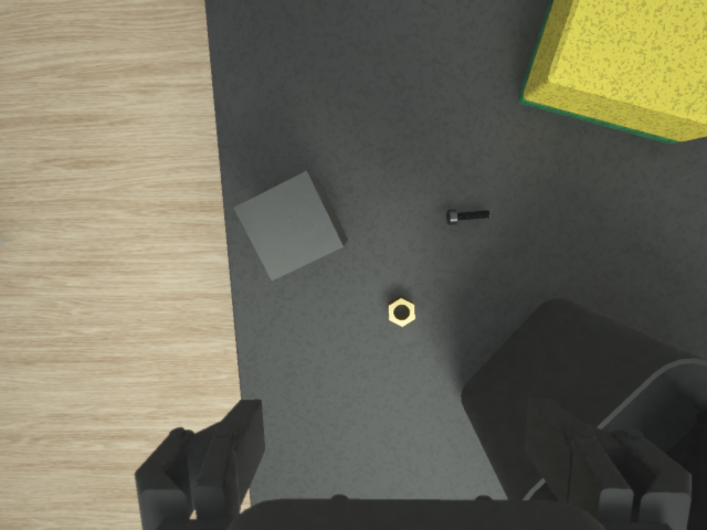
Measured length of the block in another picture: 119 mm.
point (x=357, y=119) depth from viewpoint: 201 mm
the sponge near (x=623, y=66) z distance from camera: 158 mm
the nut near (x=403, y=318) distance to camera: 214 mm
